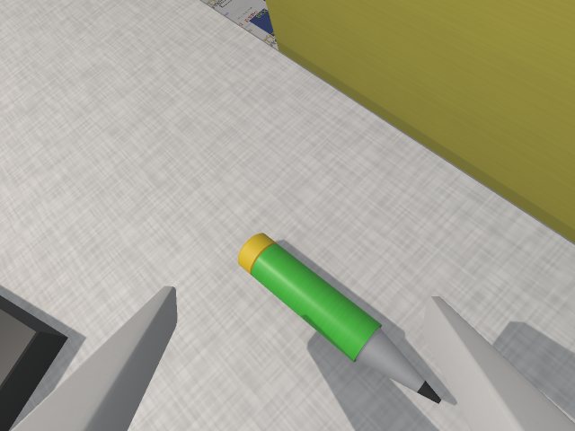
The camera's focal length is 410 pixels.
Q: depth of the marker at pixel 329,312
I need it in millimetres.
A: 160
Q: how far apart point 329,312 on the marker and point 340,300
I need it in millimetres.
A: 7
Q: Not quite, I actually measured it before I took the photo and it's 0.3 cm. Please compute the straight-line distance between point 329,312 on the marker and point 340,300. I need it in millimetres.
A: 3
